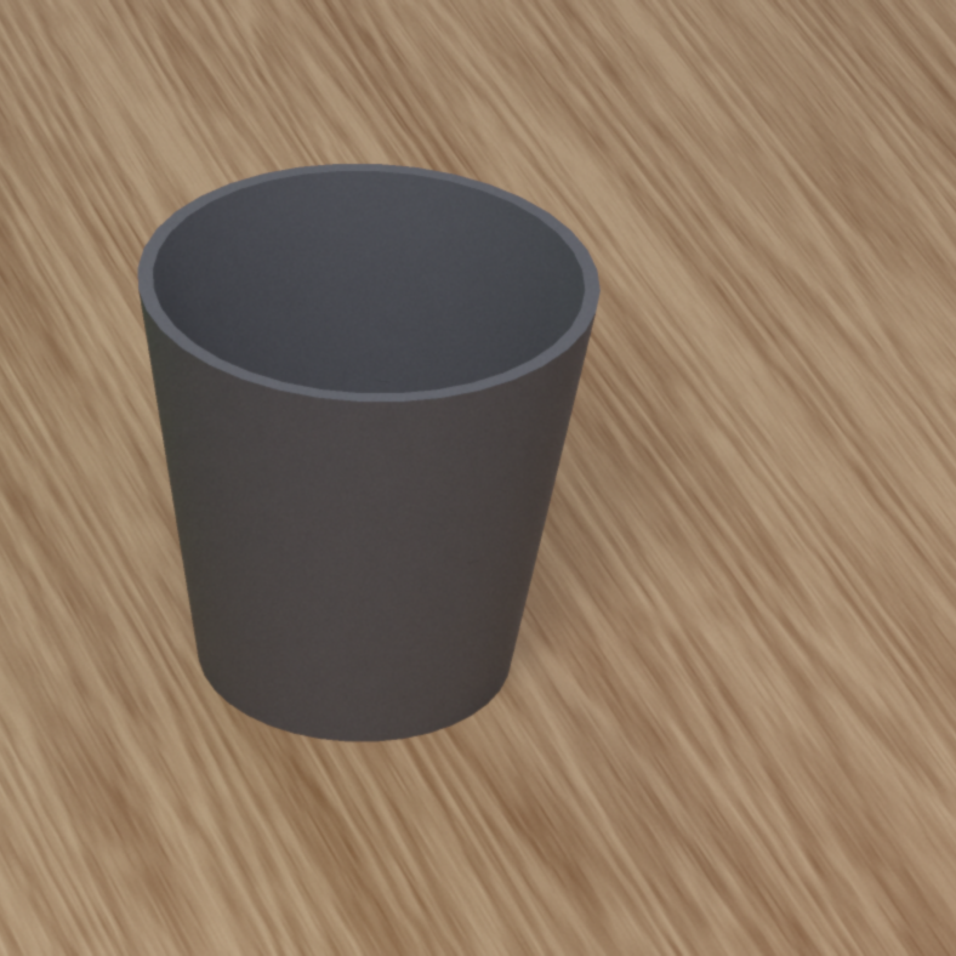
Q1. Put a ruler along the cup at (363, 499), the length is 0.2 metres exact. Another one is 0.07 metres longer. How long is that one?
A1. 0.27 metres

